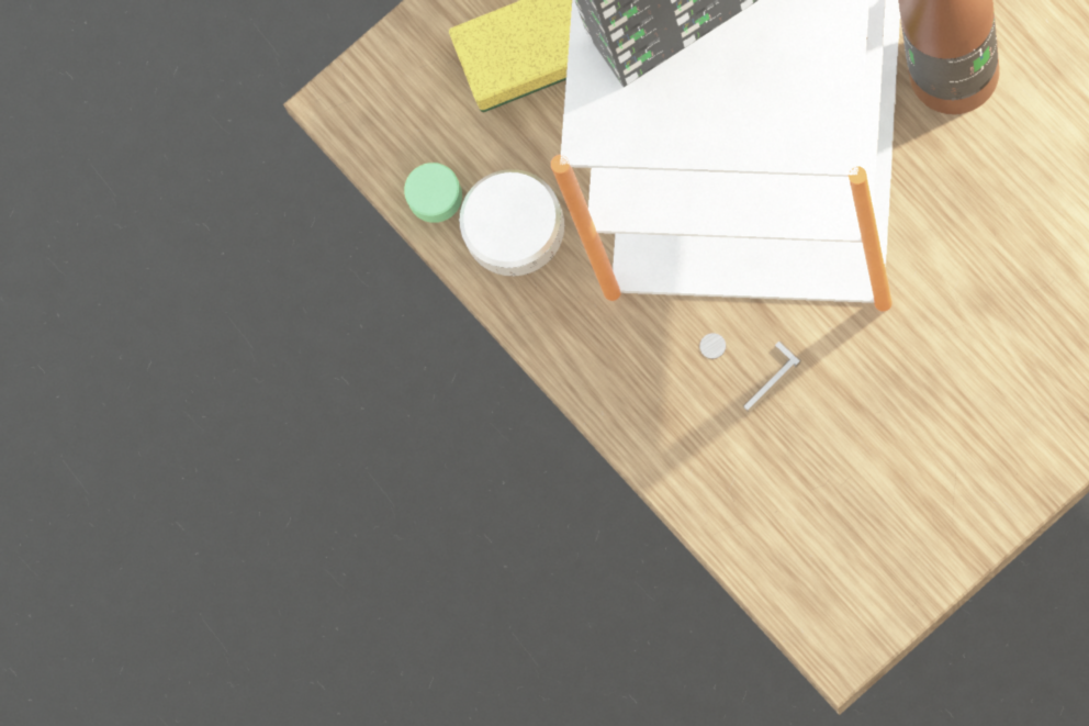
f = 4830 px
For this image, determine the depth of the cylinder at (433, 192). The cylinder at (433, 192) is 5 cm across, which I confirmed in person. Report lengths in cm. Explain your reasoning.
Actual span = 5.0 cm (given)
Endpoints: (409, 205), (457, 180)
Span in the image = sqrt((457 - 409)**2 + (205 - 180)**2) = 54 px
Distance = focal length * actual span / span in the image = 4830 * 5.0 / 54 = 447.2 cm
